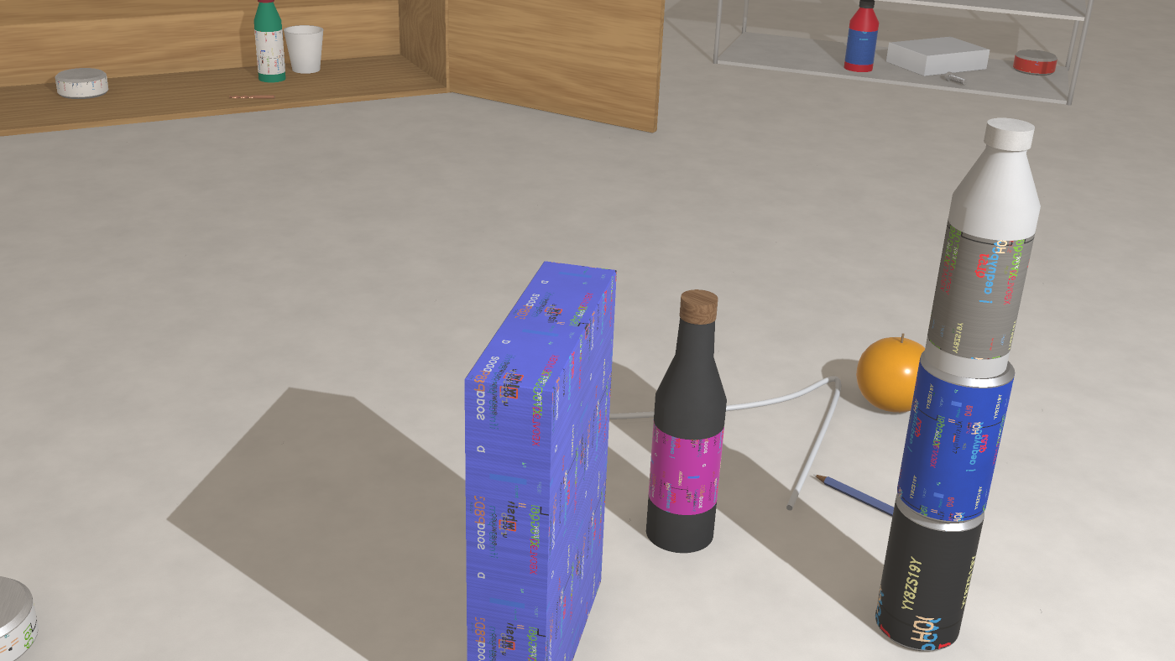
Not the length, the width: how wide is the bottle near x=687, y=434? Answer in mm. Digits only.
58

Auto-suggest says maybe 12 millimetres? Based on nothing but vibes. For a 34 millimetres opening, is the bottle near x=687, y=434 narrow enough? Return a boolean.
false

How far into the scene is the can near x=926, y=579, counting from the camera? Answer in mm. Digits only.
939

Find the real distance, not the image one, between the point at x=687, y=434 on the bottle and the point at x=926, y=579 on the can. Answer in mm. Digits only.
218

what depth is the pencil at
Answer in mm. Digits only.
1155

